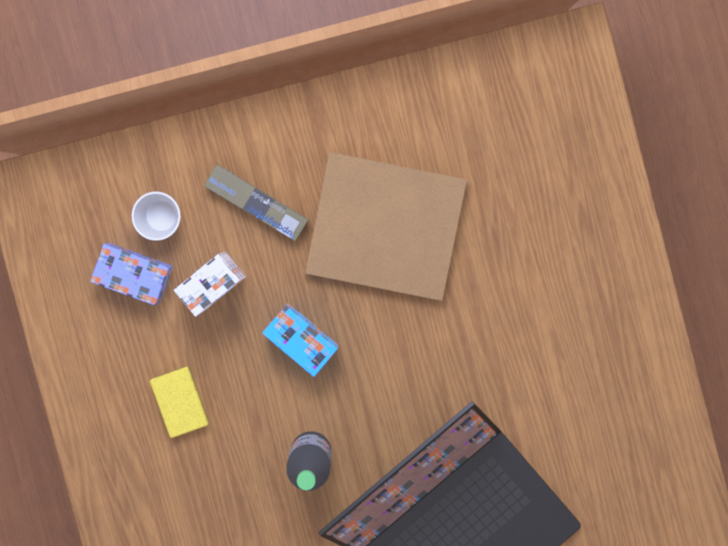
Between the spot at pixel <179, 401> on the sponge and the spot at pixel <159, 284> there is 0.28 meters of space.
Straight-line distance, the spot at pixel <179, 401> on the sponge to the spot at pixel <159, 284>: 0.28 meters.
